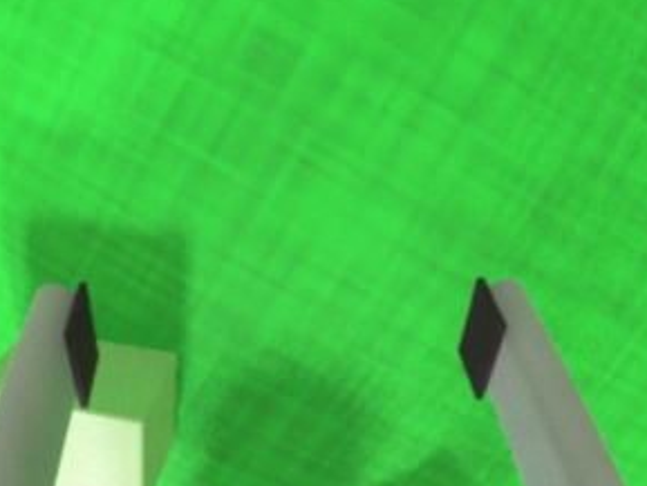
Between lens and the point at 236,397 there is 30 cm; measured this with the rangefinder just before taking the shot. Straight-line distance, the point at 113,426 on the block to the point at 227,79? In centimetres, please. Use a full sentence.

A string stretched from the point at 113,426 on the block to the point at 227,79 would measure 14.5 cm.

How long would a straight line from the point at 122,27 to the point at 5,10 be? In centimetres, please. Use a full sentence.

The vector from the point at 122,27 to the point at 5,10 has a length of 5.6 cm.

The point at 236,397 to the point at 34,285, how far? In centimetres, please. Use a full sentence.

The direct distance between the point at 236,397 and the point at 34,285 works out to 10.7 cm.

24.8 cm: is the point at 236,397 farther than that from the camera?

yes

